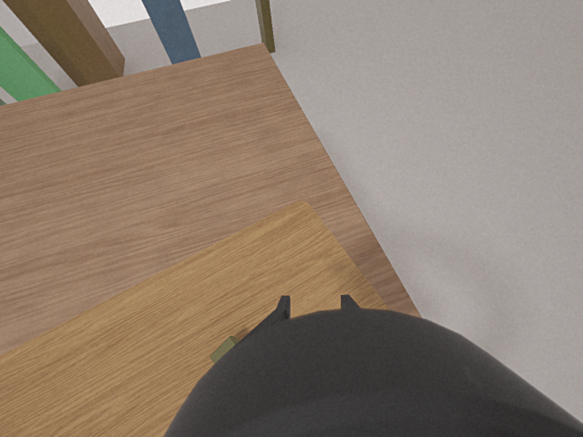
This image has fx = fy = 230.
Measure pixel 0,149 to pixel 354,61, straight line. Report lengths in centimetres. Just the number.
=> 252.7
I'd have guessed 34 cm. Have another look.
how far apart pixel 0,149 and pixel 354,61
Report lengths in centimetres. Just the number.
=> 252.7
